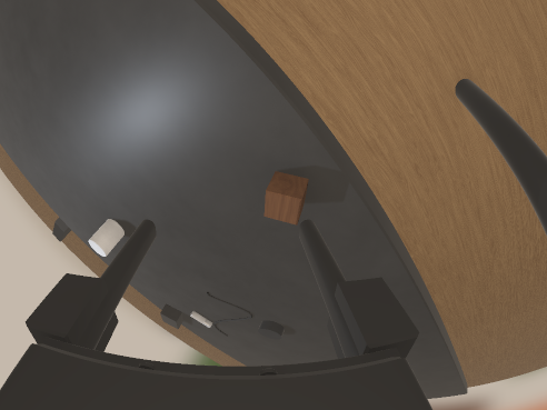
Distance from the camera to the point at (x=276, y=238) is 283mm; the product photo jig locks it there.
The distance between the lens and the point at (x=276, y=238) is 283mm.
